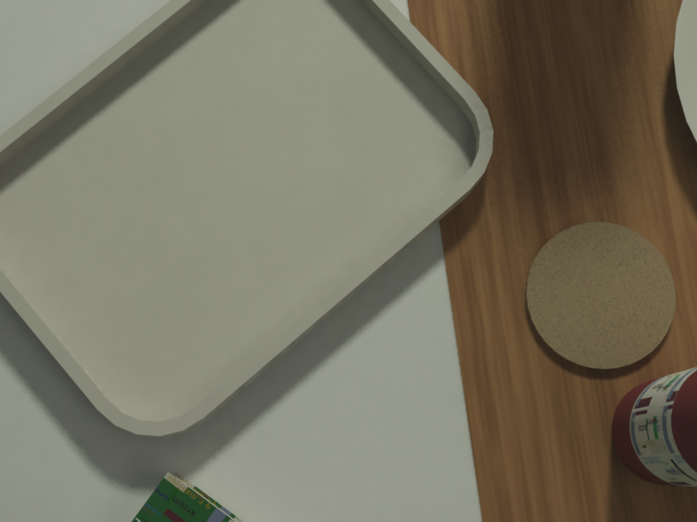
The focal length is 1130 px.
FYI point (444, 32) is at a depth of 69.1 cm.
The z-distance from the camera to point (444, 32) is 69.1 cm.
